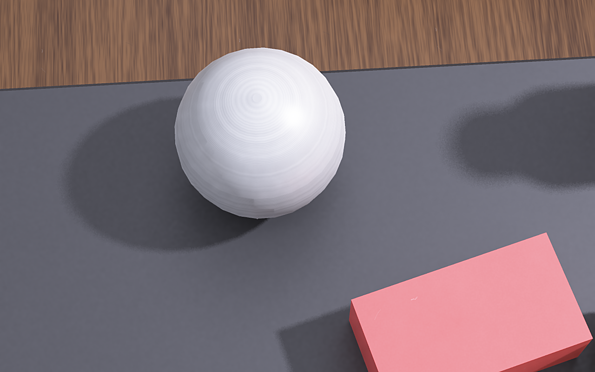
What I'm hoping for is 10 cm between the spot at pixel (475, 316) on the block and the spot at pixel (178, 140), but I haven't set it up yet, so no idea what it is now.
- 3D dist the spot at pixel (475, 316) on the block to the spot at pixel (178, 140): 13.1 cm
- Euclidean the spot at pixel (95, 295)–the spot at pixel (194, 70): 98.2 cm
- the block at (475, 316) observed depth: 50.2 cm
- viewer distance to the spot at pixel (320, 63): 150.6 cm
